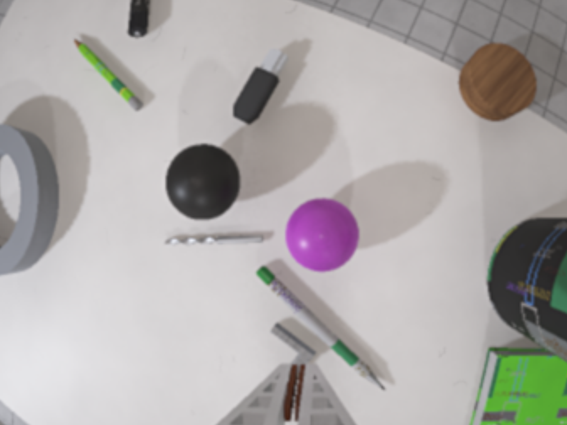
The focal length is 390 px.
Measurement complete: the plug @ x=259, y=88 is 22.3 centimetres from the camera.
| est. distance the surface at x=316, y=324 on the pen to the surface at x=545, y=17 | 26.7 centimetres |
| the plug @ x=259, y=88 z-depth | 22.3 centimetres |
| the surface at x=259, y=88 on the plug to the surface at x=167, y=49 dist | 7.8 centimetres |
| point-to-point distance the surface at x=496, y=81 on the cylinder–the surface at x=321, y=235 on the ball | 13.7 centimetres |
